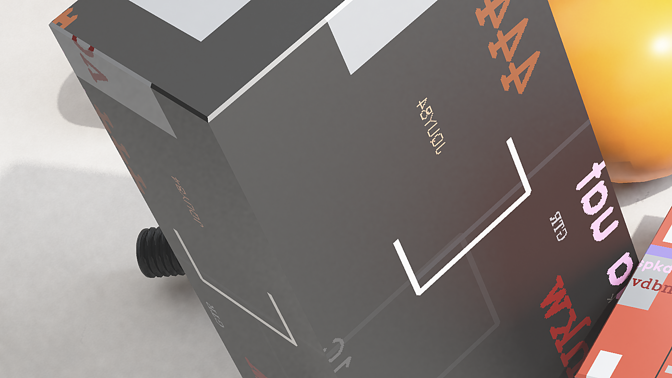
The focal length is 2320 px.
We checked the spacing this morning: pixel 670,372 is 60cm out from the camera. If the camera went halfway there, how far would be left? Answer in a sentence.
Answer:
It works out to 30cm.
